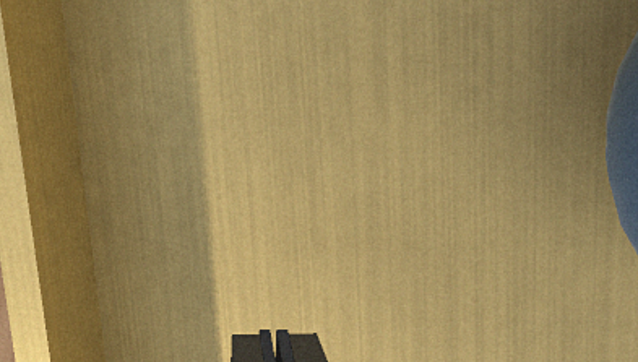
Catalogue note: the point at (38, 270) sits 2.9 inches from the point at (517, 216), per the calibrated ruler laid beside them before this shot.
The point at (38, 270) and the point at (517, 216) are 2.9 inches apart.
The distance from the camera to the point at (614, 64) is 5.2 inches.
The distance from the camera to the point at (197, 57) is 5.2 inches.
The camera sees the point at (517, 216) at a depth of 5.5 inches.
